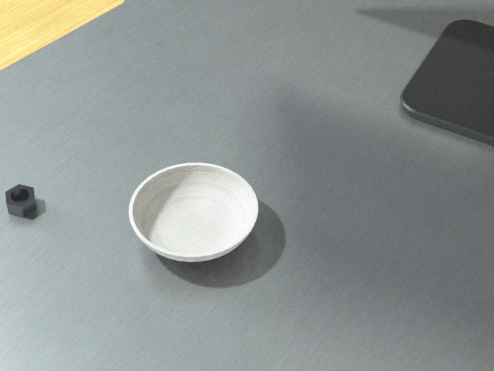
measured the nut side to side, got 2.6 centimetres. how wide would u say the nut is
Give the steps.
True span ~ 2.6 cm, as given
So the width is 2.6 cm.
